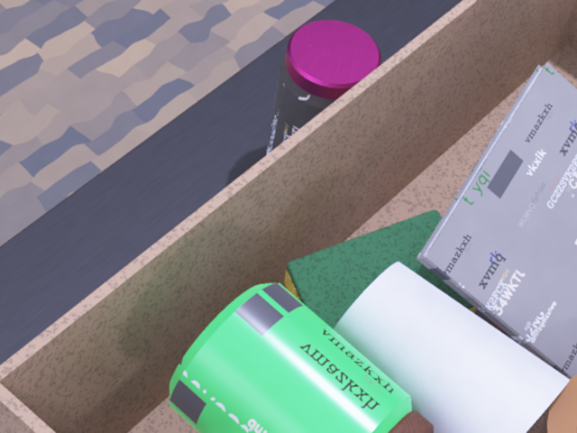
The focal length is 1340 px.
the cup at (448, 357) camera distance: 27.4 inches.
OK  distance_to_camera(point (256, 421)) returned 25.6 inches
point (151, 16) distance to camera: 79.7 inches.
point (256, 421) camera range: 25.6 inches.
